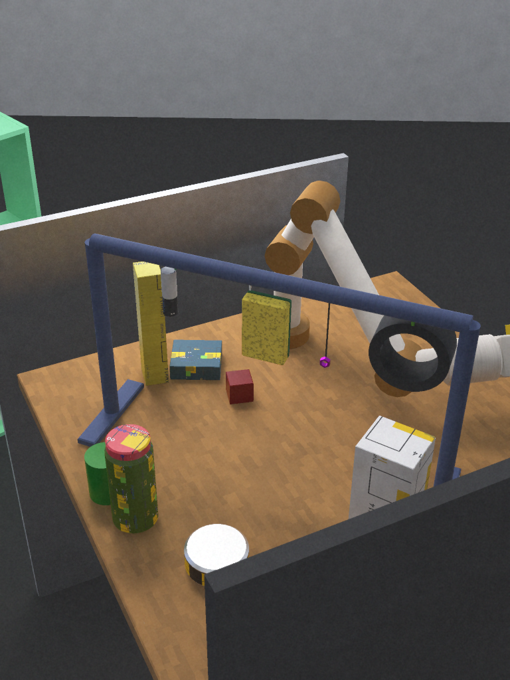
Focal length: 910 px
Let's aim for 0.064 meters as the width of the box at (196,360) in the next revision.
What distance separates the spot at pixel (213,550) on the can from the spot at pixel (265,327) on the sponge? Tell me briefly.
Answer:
I'd say 0.298 meters.
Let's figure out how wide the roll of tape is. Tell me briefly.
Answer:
Maybe 0.105 meters.
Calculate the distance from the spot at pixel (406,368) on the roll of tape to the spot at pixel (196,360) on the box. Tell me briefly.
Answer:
Estimated: 0.43 meters.
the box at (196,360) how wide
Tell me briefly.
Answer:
It's about 0.084 meters across.
